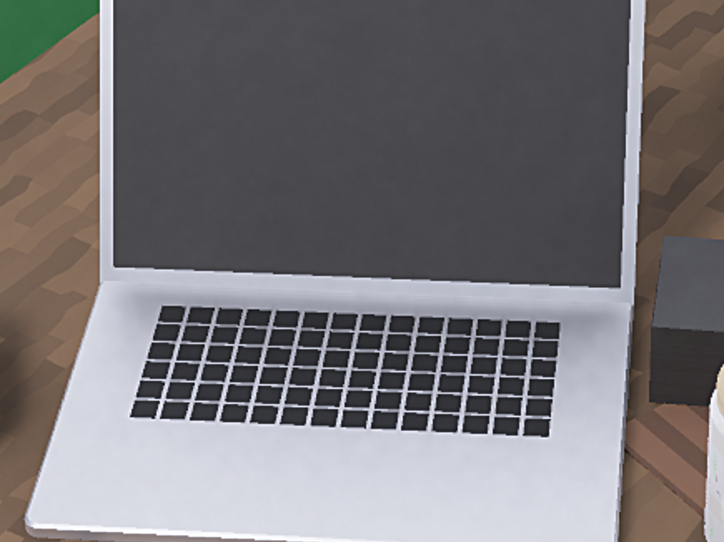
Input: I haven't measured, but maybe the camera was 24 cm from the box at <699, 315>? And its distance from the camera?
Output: 165 cm
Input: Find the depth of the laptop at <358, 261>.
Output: 176 cm
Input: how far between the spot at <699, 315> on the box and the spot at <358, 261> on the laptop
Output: 24 cm
